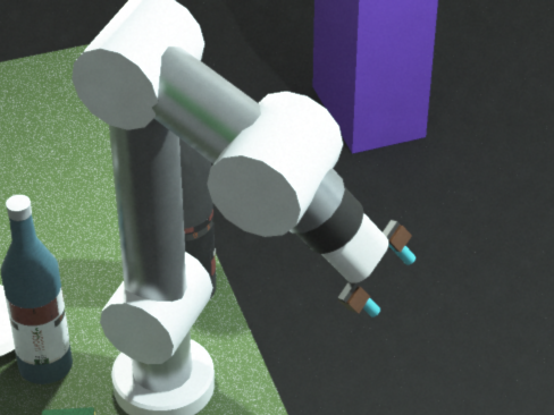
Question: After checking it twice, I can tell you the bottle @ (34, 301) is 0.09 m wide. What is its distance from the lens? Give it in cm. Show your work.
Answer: Actual size = 9.0 cm (your figure)
Opposite edges: (5, 294), (60, 284)
Apparent size = √((60 - 5)² + (294 - 284)²) = 56 px
Focal length ≈ 1440 px
Depth = focal length · actual size / apparent size = 1440 · 9.0 / 56 = 231.4 cm
